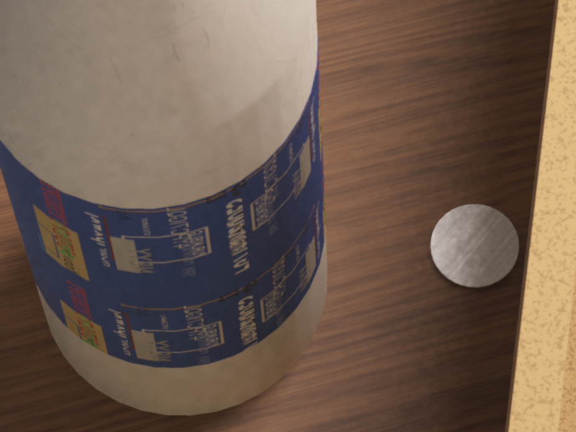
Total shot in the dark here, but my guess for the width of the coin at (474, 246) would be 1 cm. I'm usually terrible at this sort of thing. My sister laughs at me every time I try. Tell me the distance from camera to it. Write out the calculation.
Physical size ≈ 2.4 cm
Edge pixels: (430, 246), (519, 246)
Apparent size = 519 - 430 = 89 px
Focal length ≈ 3110 px
Distance = focal length * physical size / apparent size = 3110 * 2.4 / 89 = 83.9 cm
